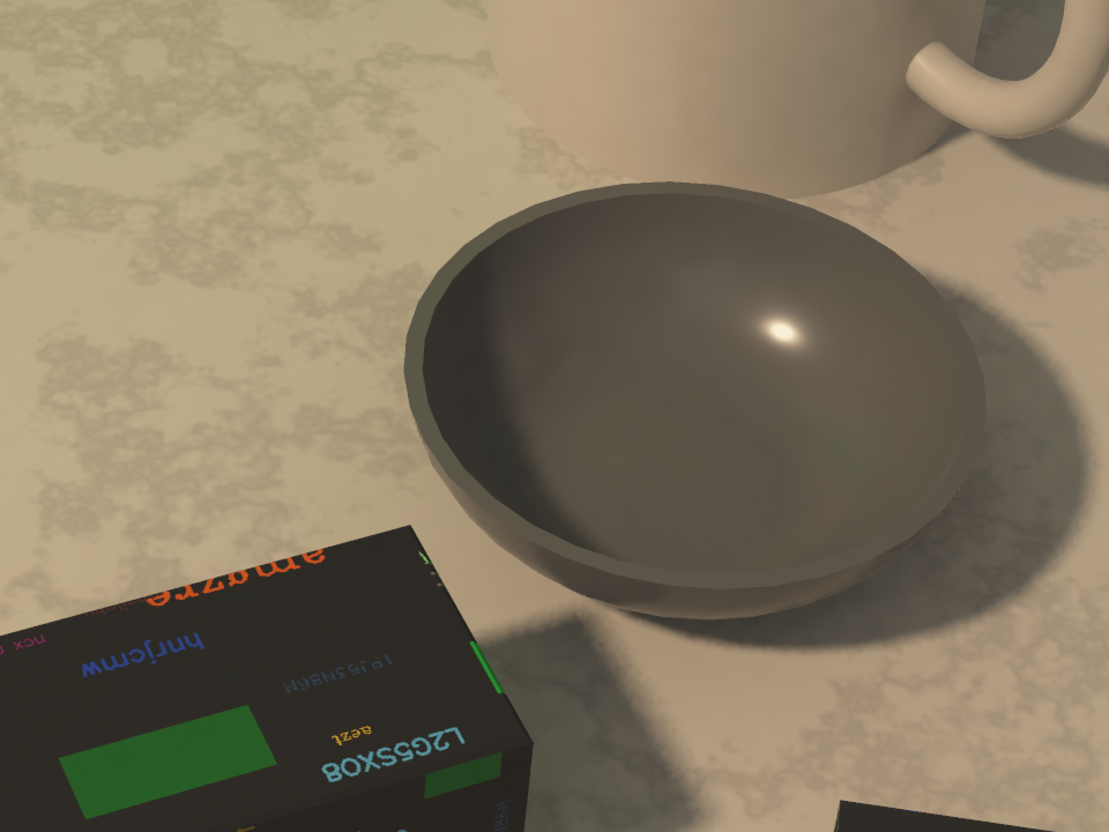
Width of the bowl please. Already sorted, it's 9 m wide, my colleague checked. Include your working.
9 m can't be right, so I'll go by the picture.
Depth ~ 57.7 cm
Opposite edges: (406, 343), (975, 457)
Size in the image = sqrt((975 - 406)**2 + (457 - 343)**2) = 580 px
Focal length ~ 3650 px
Real size = depth * size in the image / focal length = 57.7 * 580 / 3650 = 9.2 cm
